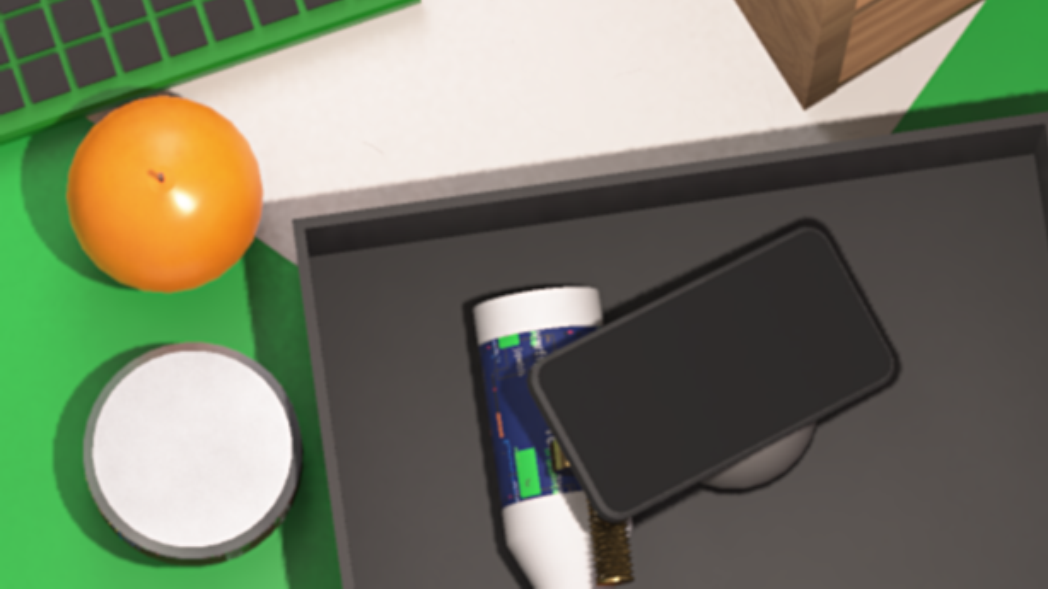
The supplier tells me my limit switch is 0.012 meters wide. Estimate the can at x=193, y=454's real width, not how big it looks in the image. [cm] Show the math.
Depth ≈ 324.2 cm
Edge pixels: (84, 454), (302, 454)
Span in pixels = 302 - 84 = 218 px
Focal length ≈ 8310 px
Actual span = depth * span in pixels / focal length = 324.2 * 218 / 8310 = 8.5 cm
